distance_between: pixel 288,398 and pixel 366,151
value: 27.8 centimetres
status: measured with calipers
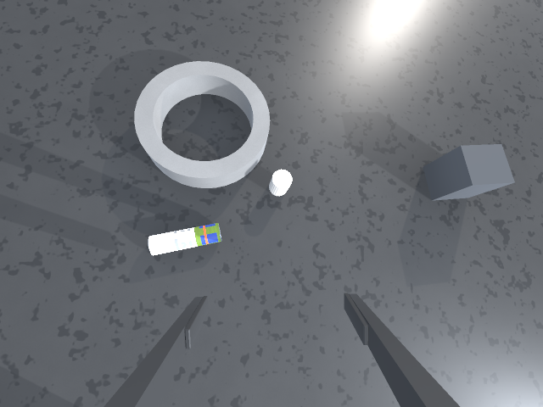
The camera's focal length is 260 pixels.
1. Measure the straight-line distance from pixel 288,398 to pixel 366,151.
27.8 centimetres
